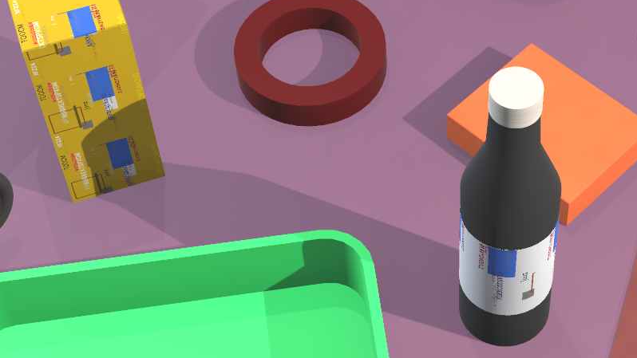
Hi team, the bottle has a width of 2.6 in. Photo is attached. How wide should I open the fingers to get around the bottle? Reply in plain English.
The physical width of the bottle comes out to 2.6 in.
